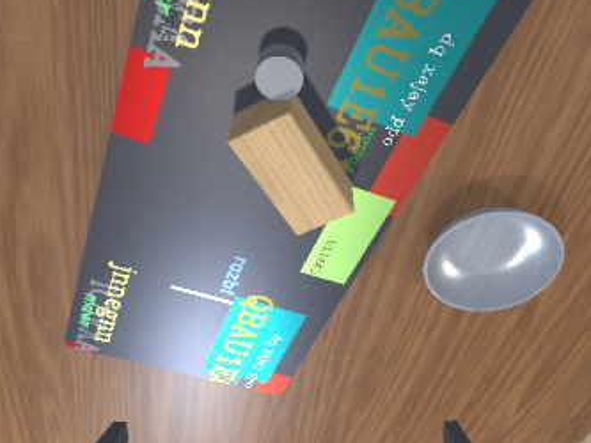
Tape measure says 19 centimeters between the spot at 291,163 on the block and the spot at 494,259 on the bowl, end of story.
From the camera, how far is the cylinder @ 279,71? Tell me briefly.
33 centimeters.
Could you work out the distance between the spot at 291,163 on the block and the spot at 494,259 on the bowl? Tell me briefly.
From what you told me, 19 centimeters.
